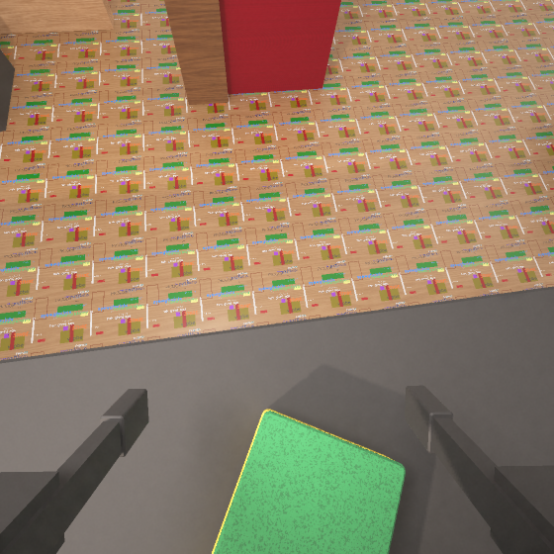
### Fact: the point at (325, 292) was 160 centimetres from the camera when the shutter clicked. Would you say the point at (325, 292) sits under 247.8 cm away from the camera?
Yes.

